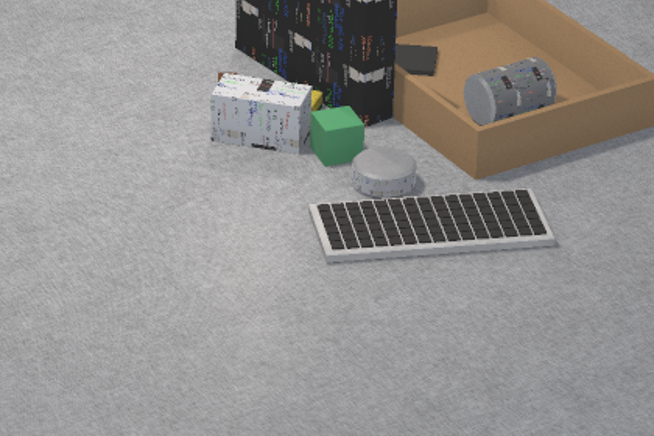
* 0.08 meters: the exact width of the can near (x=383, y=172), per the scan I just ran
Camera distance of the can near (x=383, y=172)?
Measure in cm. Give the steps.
Real size ≈ 8.0 cm, as given
Opposite edges: (352, 172), (414, 172)
Size in the image = 414 - 352 = 62 px
Focal length ≈ 3450 px
Distance from the camera = focal length × real size / size in the image = 3450 × 8.0 / 62 = 445.2 cm
